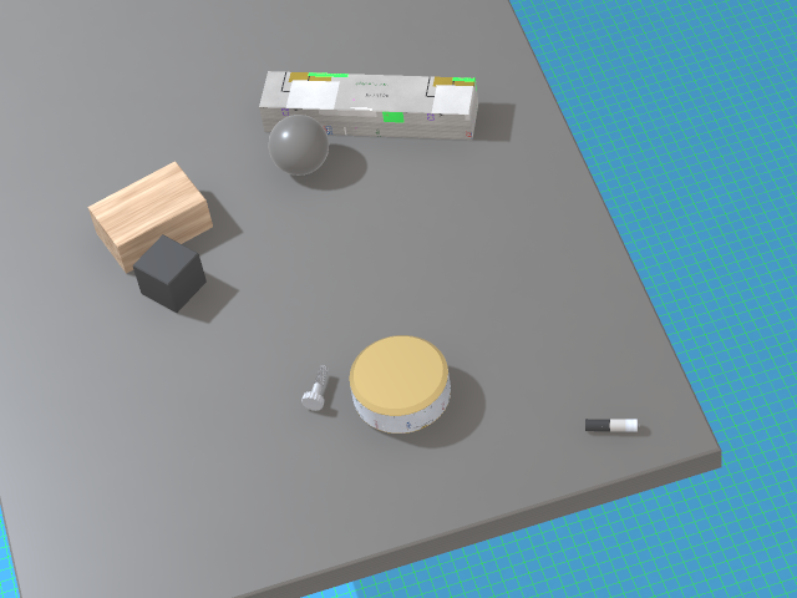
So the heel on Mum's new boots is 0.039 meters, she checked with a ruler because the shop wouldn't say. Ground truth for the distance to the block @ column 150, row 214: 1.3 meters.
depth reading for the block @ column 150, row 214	1.3 meters.
